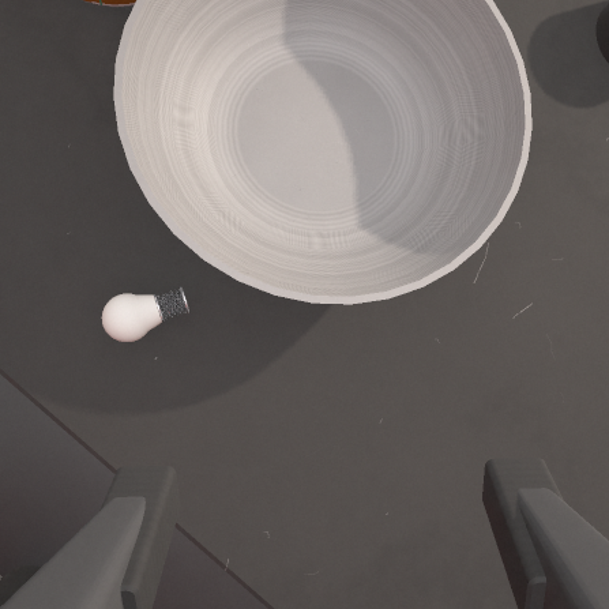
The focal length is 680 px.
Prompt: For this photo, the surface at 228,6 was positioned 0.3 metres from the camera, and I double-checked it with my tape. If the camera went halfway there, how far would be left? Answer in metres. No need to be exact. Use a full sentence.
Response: That comes to 0.15 metres.

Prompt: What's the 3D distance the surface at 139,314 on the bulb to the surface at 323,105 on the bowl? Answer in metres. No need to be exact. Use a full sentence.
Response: As the crow flies, the surface at 139,314 on the bulb to the surface at 323,105 on the bowl is 0.13 metres.

